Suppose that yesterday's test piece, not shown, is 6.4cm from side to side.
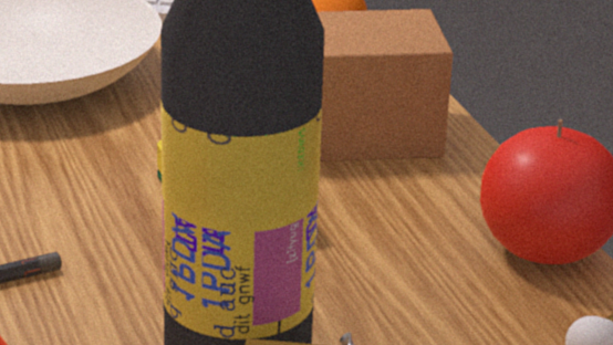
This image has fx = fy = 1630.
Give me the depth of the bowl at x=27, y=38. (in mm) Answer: 1179
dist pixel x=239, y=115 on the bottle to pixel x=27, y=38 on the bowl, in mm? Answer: 483
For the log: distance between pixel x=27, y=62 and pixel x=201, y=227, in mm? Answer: 422
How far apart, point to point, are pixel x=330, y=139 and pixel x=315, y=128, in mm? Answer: 269
